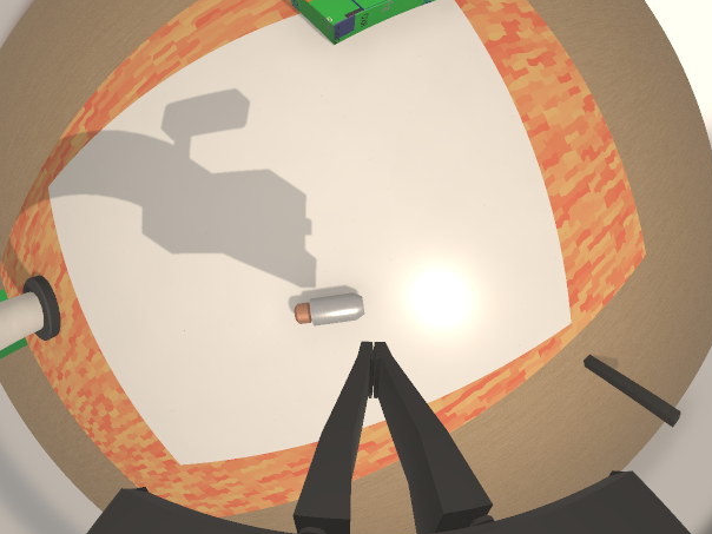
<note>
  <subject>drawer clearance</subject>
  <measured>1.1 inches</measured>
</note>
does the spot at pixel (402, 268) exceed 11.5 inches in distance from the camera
no
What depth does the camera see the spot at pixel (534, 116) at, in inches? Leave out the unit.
8.7
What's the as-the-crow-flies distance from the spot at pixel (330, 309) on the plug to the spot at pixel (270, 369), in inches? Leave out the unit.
3.7
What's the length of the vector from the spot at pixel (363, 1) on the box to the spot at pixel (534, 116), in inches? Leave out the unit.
7.8
